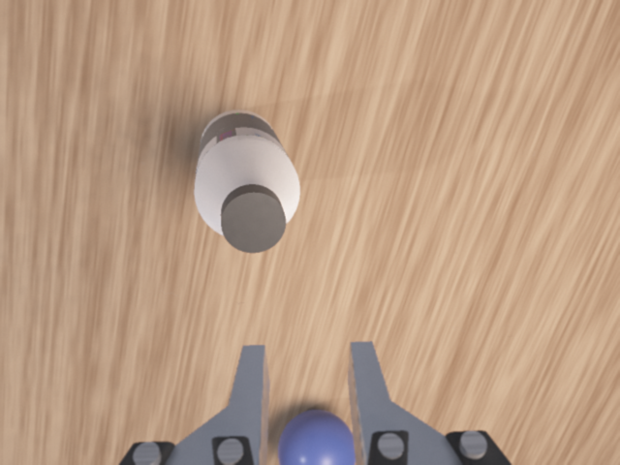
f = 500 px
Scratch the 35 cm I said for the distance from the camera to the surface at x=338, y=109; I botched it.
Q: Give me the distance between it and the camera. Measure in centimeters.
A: 36.7
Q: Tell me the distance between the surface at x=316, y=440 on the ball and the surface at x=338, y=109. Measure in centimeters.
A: 27.1
